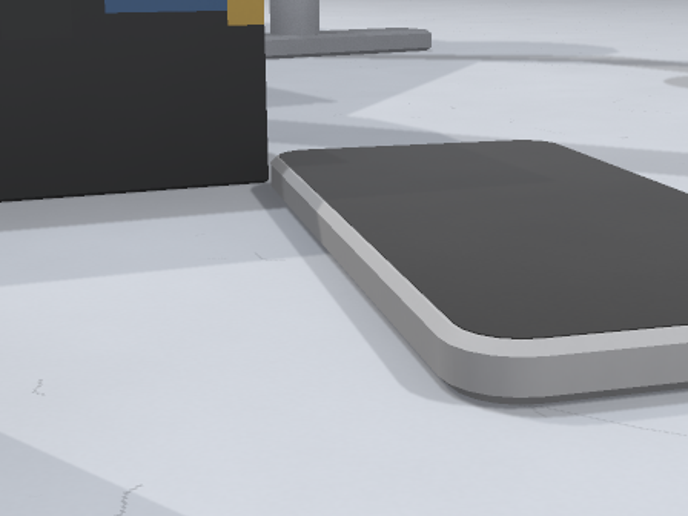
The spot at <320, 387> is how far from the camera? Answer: About 14.5 cm.
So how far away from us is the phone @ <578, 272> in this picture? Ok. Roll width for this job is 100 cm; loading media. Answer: About 16.4 cm.
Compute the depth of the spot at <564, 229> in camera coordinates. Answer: About 19 cm.
